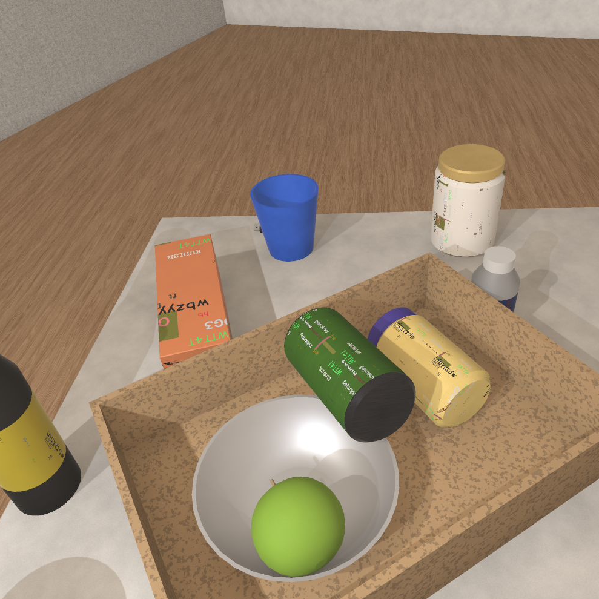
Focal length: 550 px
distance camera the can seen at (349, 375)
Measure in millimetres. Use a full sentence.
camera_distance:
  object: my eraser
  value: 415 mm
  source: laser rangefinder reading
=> The range from the camera to the can seen at (349, 375) is 430 mm.
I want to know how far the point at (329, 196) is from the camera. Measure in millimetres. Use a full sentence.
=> The distance between the lens and the point at (329, 196) is 2124 mm.
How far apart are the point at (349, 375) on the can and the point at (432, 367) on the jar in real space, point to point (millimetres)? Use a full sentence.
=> The vector from the point at (349, 375) on the can to the point at (432, 367) on the jar has a length of 103 mm.
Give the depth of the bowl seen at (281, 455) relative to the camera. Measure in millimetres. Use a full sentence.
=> The bowl seen at (281, 455) is at a depth of 503 mm.
